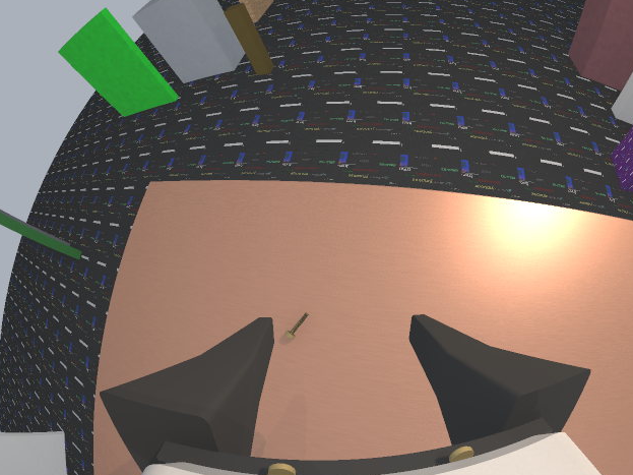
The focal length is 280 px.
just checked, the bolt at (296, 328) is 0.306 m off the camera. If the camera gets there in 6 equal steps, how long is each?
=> That would be 0.051 m.
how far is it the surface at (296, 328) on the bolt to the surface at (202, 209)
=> I get 0.239 m.
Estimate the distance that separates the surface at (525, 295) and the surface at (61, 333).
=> 3.326 m
